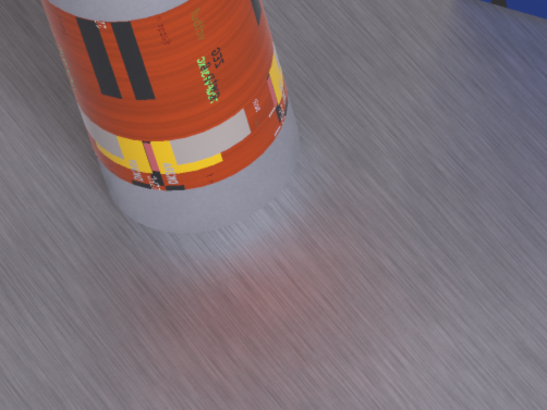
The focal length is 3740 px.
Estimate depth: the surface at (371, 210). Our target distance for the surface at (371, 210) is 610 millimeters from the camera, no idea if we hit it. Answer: 837 millimeters
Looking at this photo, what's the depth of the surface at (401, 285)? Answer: 821 millimeters
